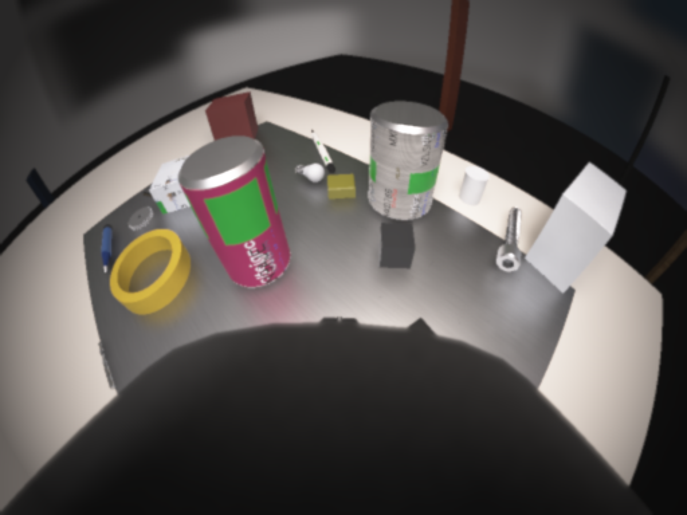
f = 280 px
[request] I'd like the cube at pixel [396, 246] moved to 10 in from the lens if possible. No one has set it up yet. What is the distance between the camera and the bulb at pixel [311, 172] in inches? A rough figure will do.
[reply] 13
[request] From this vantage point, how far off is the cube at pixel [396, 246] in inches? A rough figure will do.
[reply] 9
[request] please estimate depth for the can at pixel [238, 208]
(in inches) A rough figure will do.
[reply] 7
